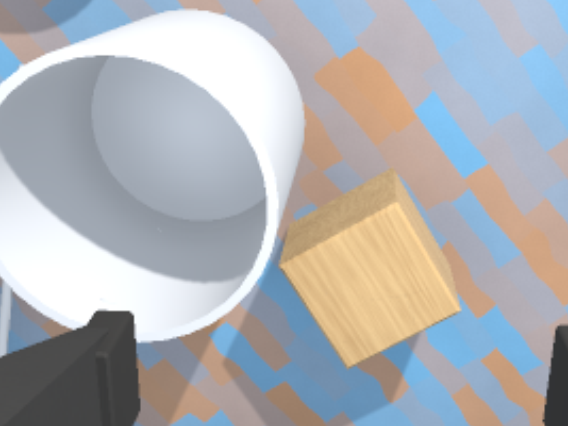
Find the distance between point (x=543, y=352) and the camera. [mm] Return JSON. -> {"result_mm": 346}
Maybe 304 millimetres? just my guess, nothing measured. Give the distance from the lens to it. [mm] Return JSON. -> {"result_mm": 346}
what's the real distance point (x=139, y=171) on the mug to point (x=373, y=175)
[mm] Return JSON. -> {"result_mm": 93}
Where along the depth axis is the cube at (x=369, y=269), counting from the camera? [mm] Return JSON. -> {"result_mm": 289}
